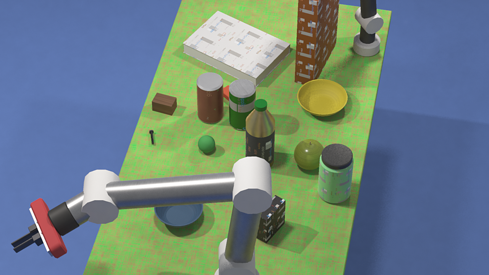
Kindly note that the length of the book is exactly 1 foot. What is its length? It's 1 foot, as stated.
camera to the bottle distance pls 12.5 feet from the camera.
